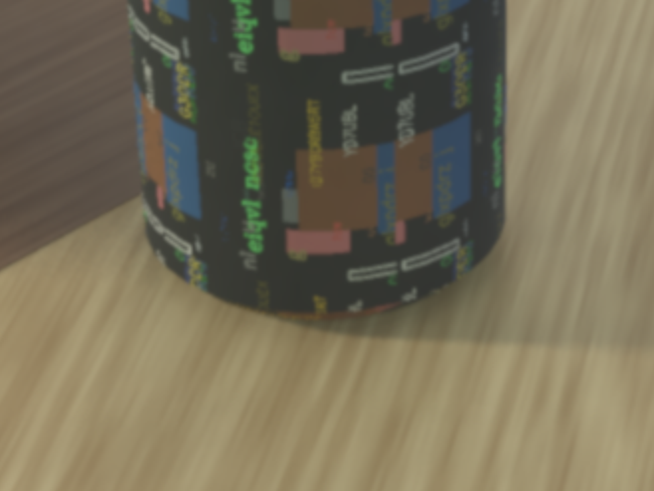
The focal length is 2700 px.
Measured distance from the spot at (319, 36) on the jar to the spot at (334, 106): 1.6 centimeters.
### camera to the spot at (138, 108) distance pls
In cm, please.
The spot at (138, 108) has a depth from the camera of 56.9 centimeters.

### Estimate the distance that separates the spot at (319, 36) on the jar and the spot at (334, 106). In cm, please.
A string stretched from the spot at (319, 36) on the jar to the spot at (334, 106) would measure 1.6 centimeters.

